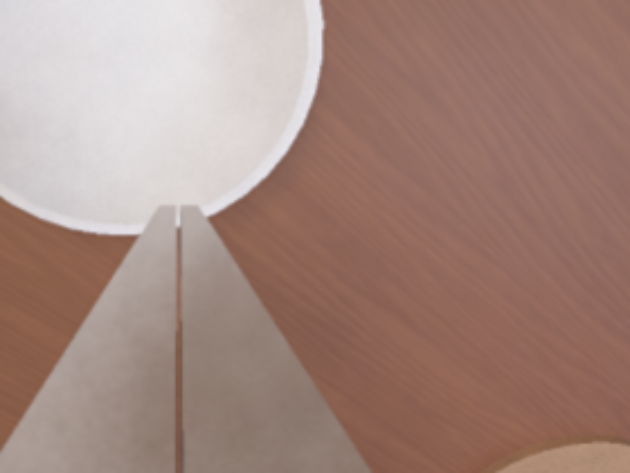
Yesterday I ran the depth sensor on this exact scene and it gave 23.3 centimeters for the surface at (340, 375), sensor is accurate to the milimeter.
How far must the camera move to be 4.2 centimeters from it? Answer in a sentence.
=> Going by the figure you gave, it's 19.1 centimeters.
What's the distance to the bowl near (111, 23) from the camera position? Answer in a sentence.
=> Relative to the camera, the bowl near (111, 23) sits at a depth of 12.8 centimeters.
